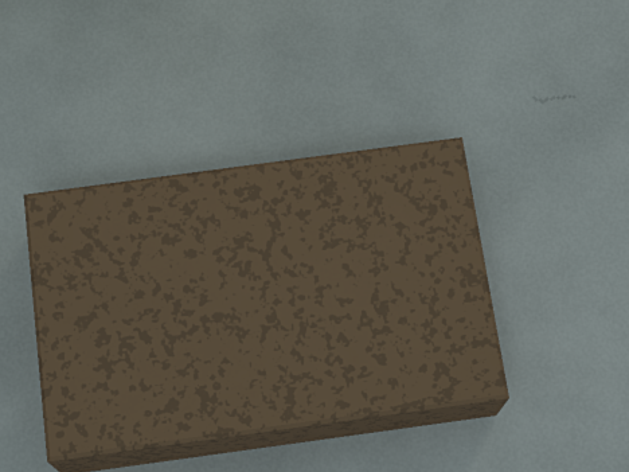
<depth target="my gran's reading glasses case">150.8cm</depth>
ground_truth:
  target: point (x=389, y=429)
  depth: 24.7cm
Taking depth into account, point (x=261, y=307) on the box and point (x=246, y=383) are 1.2cm apart.
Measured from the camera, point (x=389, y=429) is 24.7cm away.
